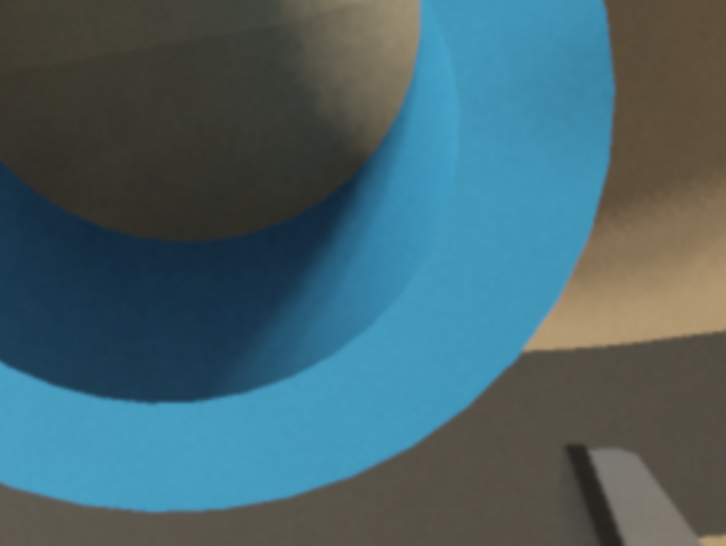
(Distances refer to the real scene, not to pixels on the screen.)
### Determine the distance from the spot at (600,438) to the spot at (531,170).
About 94 millimetres.

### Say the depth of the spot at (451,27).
About 144 millimetres.

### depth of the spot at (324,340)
About 170 millimetres.

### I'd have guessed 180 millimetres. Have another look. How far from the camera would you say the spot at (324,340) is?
About 170 millimetres.

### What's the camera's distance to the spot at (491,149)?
About 152 millimetres.

